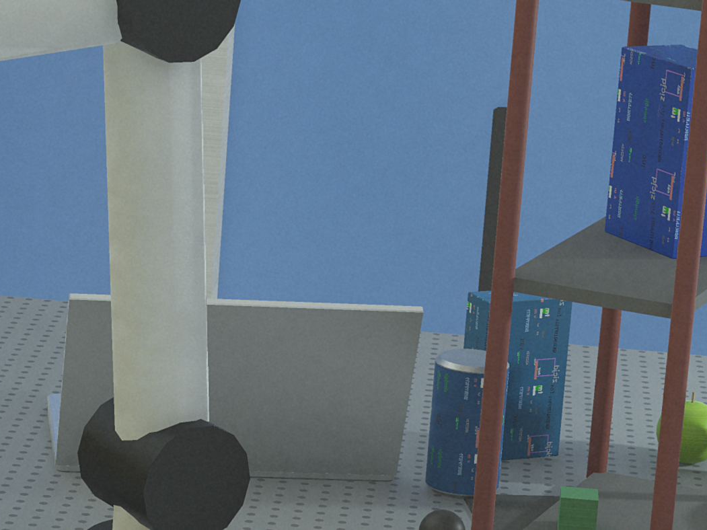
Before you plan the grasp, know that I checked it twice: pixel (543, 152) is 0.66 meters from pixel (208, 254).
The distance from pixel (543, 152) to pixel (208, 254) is 0.66 meters.
